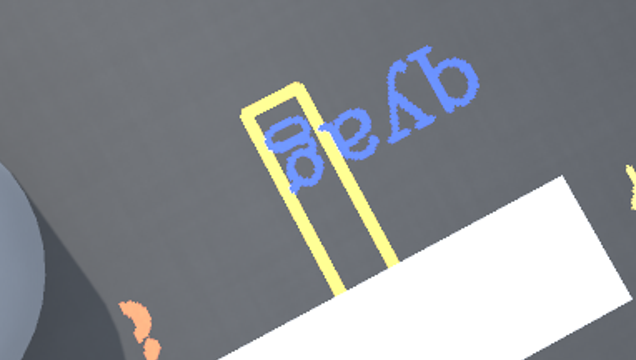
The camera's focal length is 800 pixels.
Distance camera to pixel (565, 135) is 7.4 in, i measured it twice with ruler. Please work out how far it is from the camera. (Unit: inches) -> 7.4
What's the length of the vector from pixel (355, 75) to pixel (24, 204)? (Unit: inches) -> 3.1
